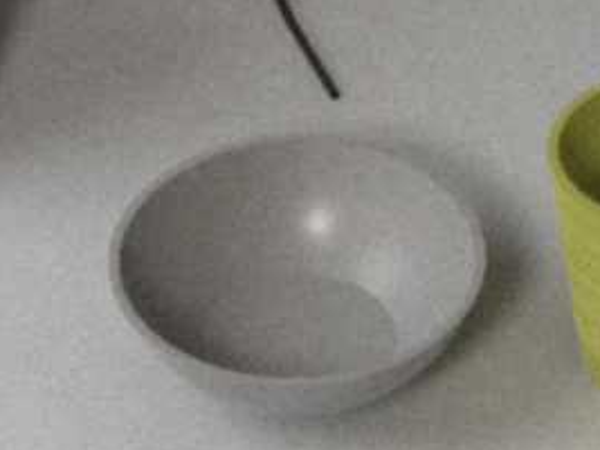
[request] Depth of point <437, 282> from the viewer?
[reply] 178 cm
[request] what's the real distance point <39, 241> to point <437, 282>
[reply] 12 cm
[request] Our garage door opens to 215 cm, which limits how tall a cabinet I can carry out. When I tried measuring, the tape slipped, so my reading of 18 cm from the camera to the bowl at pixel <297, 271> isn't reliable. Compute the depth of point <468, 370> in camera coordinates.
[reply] 177 cm
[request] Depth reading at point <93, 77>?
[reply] 188 cm
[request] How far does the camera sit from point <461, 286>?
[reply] 176 cm
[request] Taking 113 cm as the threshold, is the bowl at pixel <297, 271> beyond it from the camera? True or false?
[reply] True
